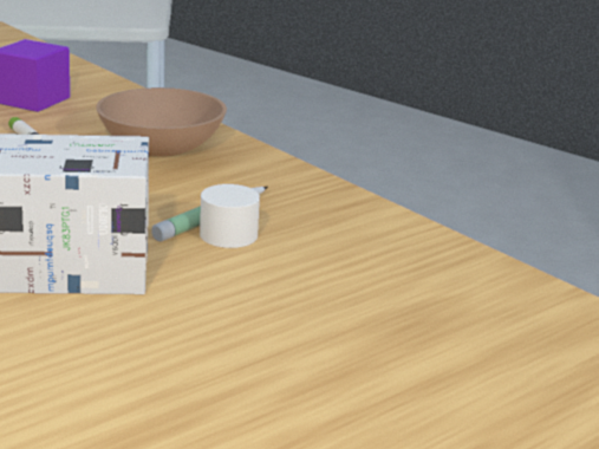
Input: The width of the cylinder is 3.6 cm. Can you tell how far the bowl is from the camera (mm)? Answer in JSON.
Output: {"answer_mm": 860}
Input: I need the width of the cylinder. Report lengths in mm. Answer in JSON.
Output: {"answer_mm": 36}
